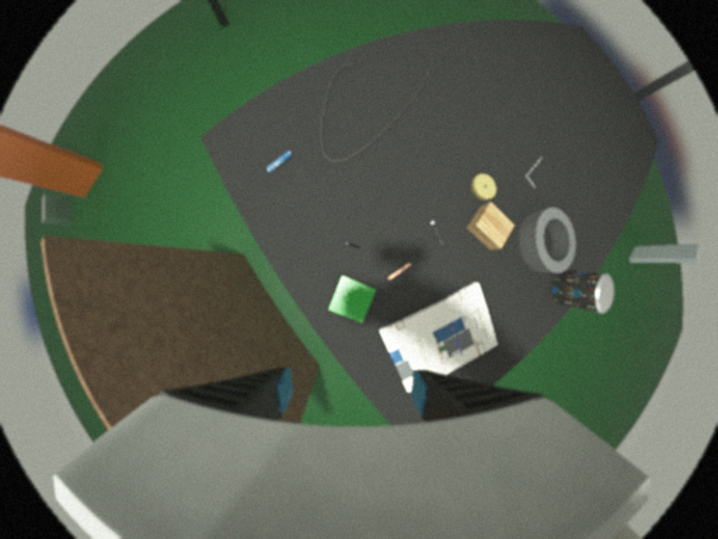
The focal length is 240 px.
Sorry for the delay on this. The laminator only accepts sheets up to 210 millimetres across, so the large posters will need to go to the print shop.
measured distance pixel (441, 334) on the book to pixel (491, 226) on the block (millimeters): 186
